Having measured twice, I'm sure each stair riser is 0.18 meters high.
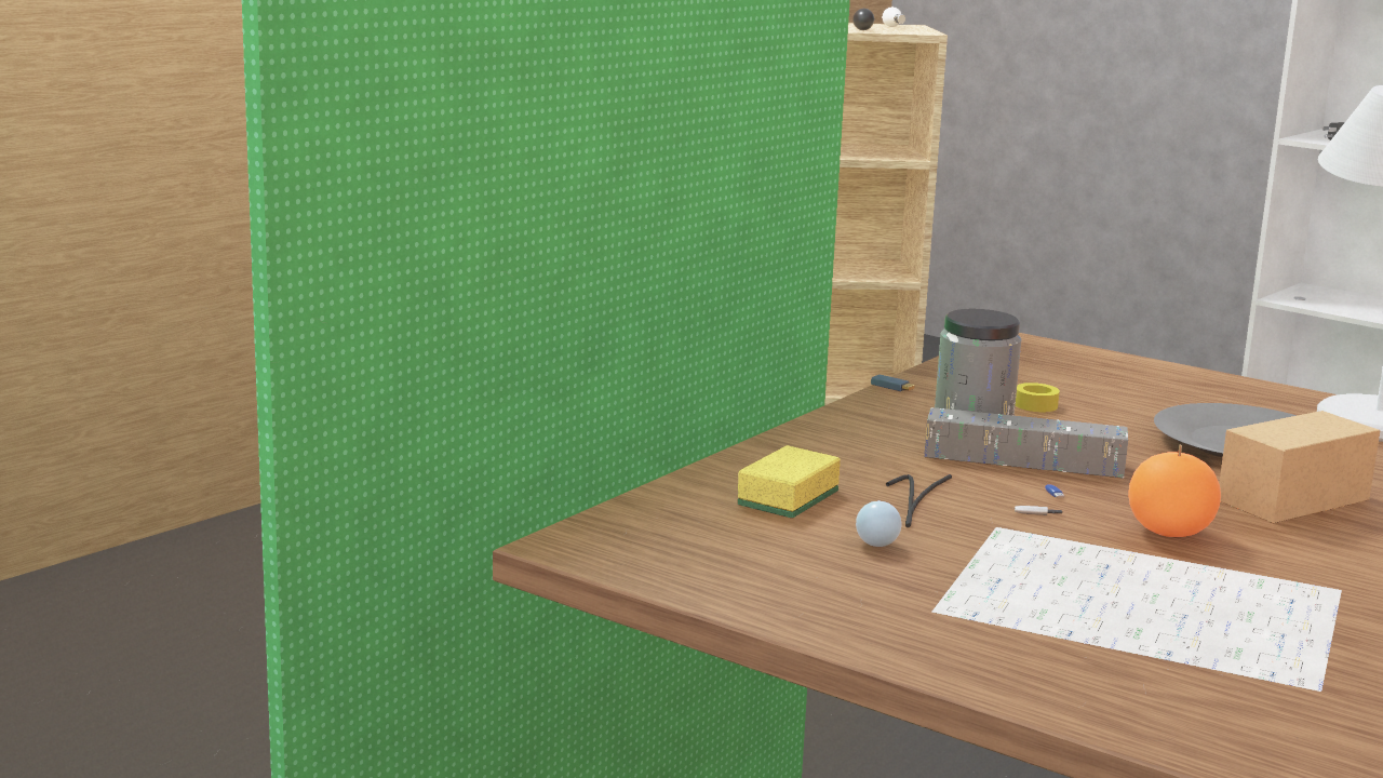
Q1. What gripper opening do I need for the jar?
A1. 0.08 meters

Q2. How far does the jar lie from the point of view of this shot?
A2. 1.76 meters

